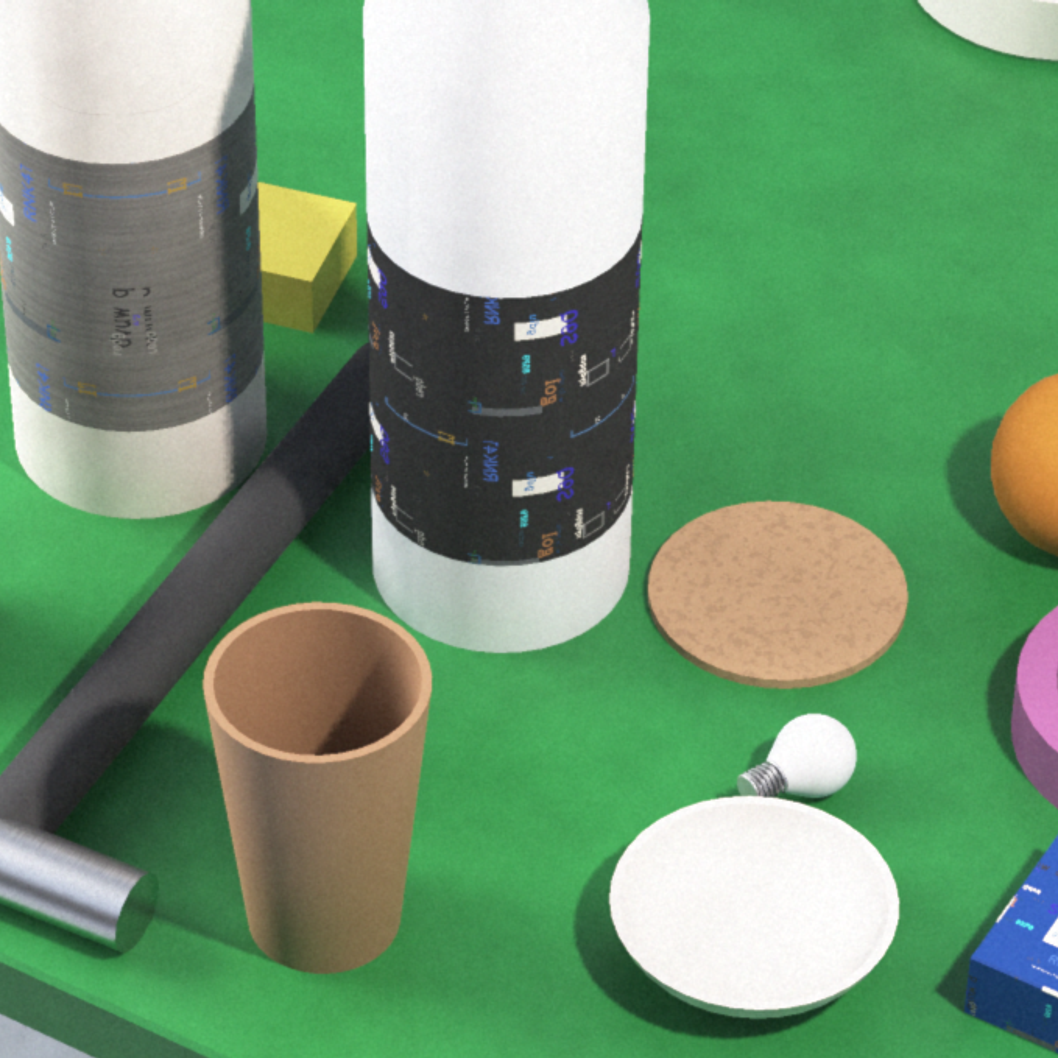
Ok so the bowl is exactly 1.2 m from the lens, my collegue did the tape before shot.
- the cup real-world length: 0.09 m
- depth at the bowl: 1.2 m
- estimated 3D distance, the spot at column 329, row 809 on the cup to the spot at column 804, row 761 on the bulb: 0.15 m
